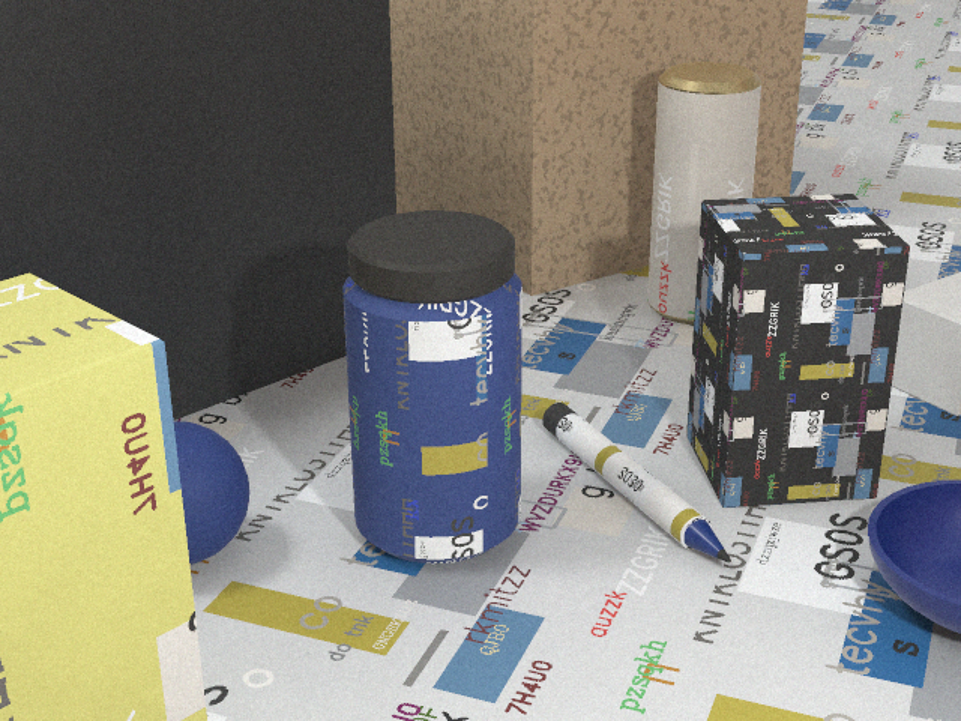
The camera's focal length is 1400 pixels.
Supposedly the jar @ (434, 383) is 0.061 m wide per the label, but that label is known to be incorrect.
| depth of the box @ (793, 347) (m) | 0.564 |
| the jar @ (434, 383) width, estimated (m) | 0.066 |
